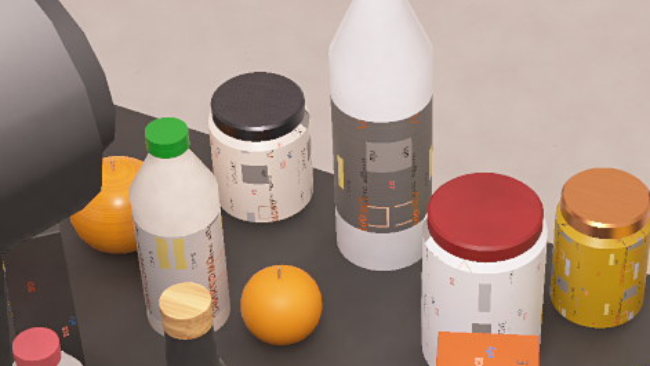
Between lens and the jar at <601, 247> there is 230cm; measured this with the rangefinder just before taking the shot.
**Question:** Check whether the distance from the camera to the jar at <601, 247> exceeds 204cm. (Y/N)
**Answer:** Y

